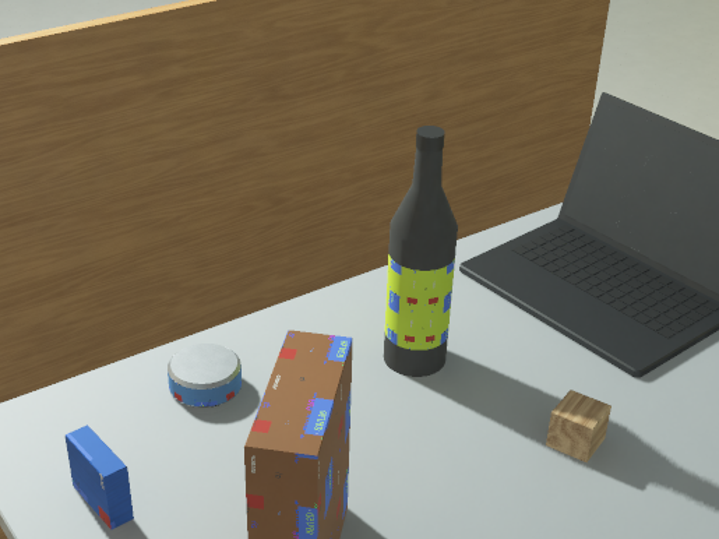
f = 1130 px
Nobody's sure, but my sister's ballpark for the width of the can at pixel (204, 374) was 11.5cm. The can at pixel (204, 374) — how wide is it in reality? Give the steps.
Depth ≈ 129.5 cm
Endpoints: (168, 375), (240, 375)
Size in pixels = 240 - 168 = 72 px
Physical size = depth × size in pixels / focal length = 129.5 × 72 / 1130 = 8.3 cm
